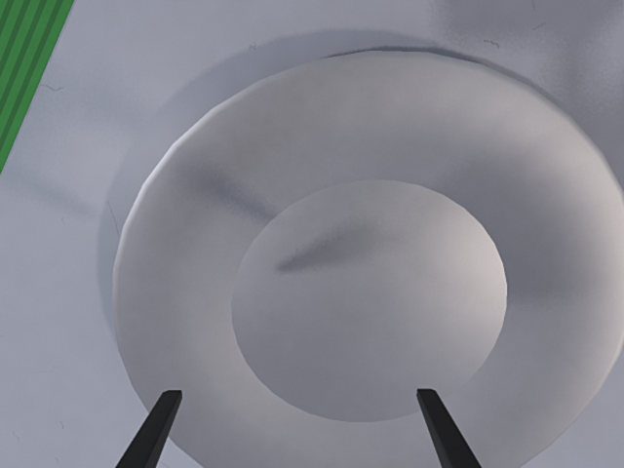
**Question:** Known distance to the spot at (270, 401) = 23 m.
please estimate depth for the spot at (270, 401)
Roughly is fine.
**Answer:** I think there's been a mix-up: it looks like 23 cm, not 23 m.

